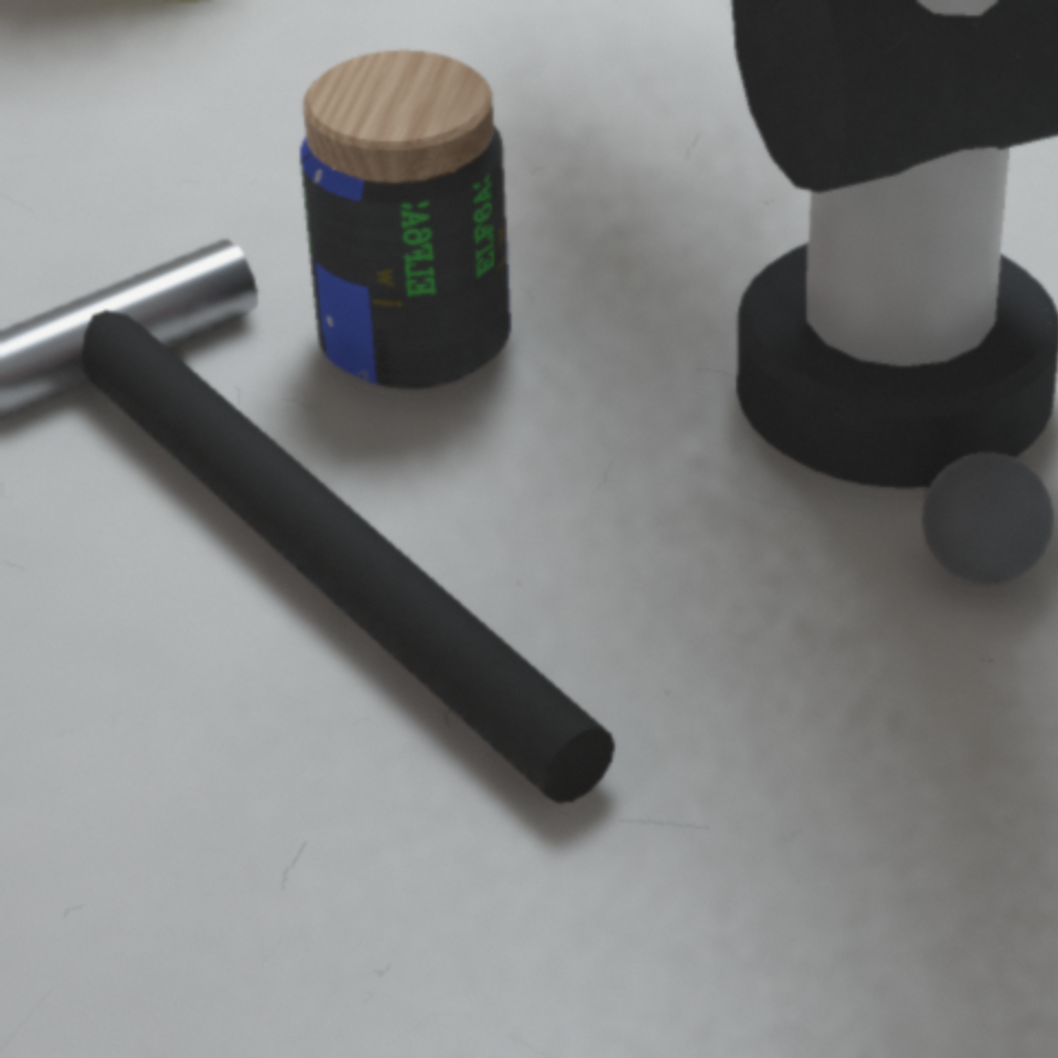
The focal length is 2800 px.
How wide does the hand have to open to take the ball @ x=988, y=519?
39 millimetres
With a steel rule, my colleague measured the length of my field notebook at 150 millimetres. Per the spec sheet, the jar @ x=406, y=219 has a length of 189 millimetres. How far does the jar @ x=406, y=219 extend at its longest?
189 millimetres
